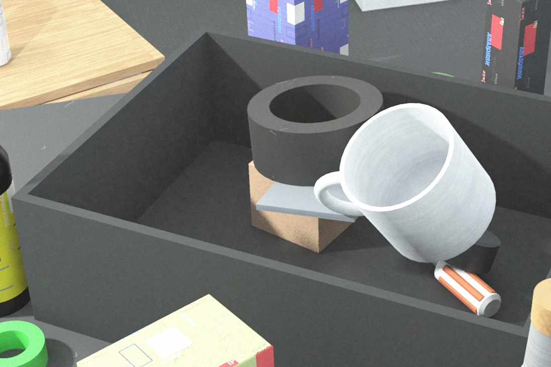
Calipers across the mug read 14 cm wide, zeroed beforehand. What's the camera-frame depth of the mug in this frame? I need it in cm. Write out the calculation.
Real size ≈ 14.0 cm (from the question)
Edge pixels: (353, 136), (480, 236)
Size in the image = √((480 − 353)² + (236 − 136)²) = 162 px
Focal length ≈ 1220 px
Depth = focal length × real size / size in the image = 1220 × 14.0 / 162 = 105.4 cm
